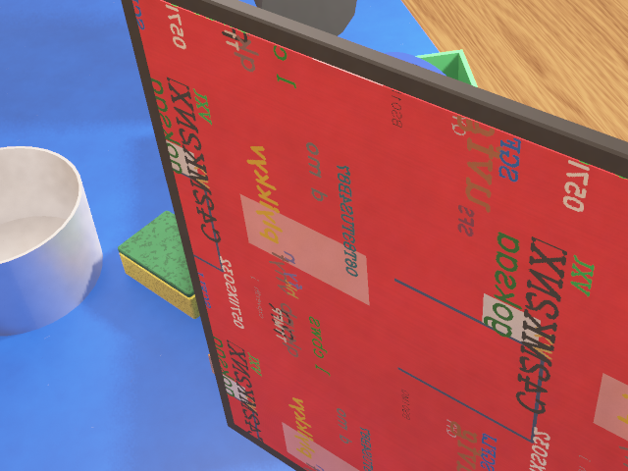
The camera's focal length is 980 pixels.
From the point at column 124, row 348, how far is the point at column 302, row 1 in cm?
40.3cm
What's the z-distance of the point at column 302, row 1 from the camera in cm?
102.5cm
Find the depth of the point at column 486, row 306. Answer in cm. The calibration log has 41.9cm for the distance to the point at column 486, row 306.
41.9cm
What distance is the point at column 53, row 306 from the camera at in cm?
92.8cm
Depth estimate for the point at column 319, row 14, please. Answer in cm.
104cm
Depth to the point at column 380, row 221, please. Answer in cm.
43.1cm
